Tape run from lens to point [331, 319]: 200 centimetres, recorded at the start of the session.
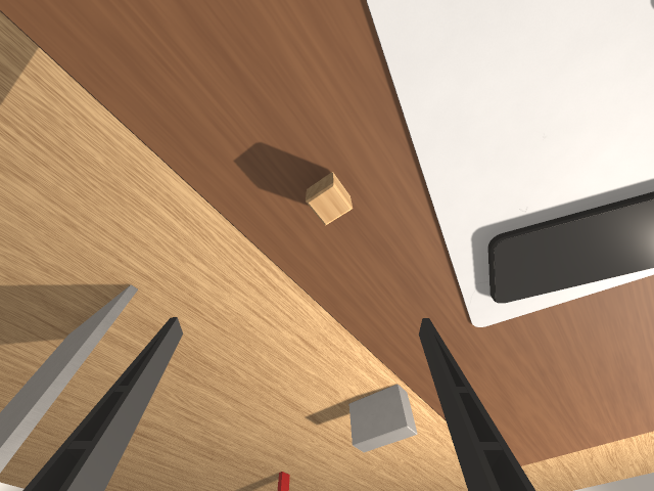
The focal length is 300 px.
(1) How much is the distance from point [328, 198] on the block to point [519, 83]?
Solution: ~17 centimetres
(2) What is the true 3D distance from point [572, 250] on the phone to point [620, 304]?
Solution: ~15 centimetres
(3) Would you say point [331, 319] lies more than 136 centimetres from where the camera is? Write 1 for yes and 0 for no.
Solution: 1
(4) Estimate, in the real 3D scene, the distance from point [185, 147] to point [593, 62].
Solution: ~32 centimetres
